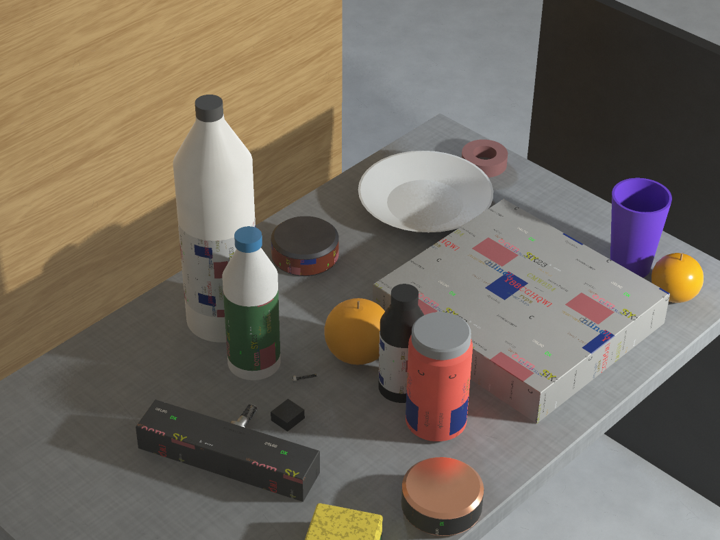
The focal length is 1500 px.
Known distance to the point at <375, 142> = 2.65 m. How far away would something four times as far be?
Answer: 10.6 m
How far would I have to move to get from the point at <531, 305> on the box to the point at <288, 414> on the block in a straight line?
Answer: 0.26 m
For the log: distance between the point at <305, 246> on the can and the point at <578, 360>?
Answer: 0.31 m
